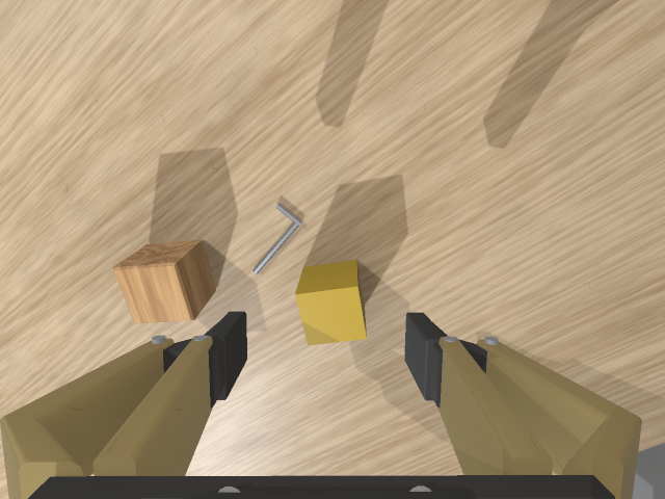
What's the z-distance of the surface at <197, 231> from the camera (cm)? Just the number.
20.8
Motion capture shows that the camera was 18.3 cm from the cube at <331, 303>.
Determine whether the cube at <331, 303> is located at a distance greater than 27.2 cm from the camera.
No
